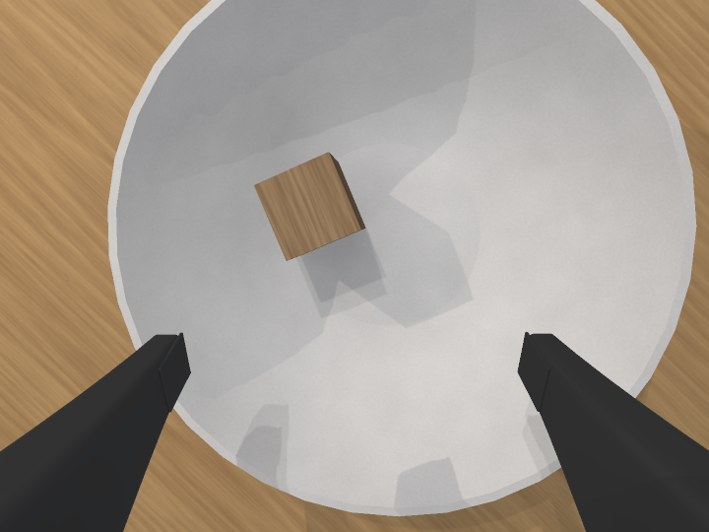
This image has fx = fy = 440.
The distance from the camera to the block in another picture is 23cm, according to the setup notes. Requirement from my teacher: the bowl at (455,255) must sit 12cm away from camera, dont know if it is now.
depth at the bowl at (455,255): 19cm.
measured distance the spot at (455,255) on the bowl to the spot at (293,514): 14cm.
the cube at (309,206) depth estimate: 16cm.
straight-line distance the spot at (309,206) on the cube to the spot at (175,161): 5cm.
